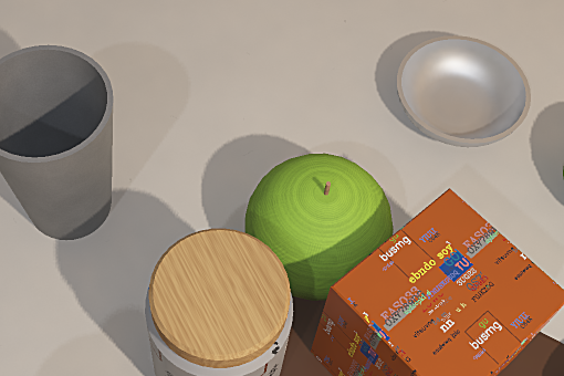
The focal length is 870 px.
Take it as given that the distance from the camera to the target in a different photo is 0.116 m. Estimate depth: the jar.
About 0.39 m from the camera.
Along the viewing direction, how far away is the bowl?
About 0.575 m.
